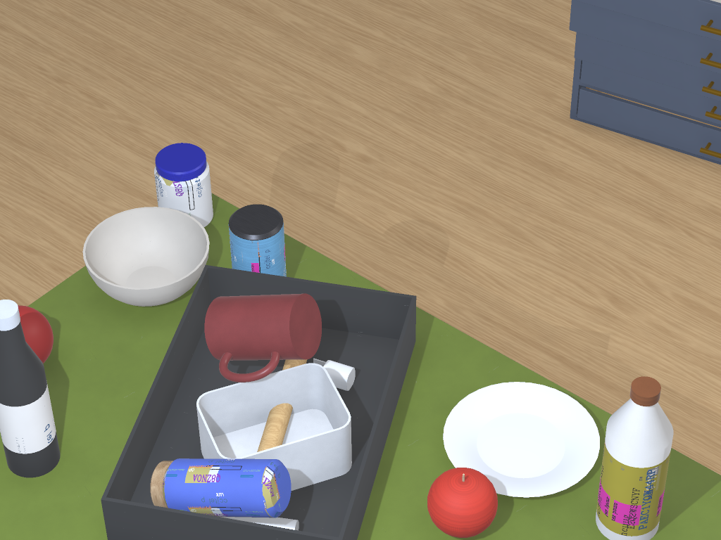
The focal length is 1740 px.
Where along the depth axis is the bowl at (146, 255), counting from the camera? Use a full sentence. Measured from the camera, the bowl at (146, 255) is 222 cm away.
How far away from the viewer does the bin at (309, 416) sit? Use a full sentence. The camera sees the bin at (309, 416) at a depth of 201 cm.
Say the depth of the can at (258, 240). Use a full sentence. Along the camera's viewing axis, the can at (258, 240) is 207 cm out.
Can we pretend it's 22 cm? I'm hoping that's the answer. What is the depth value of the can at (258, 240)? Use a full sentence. The distance between the lens and the can at (258, 240) is 207 cm.
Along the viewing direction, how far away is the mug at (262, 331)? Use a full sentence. In camera coordinates, the mug at (262, 331) has a depth of 194 cm.
